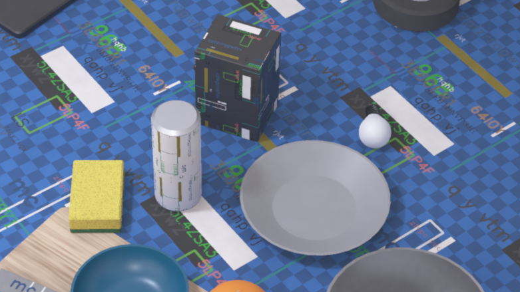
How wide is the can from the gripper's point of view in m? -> 0.05
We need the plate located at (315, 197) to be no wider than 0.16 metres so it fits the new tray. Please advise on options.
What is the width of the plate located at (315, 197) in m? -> 0.17
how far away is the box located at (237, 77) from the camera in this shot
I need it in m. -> 1.65
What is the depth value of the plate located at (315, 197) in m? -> 1.66
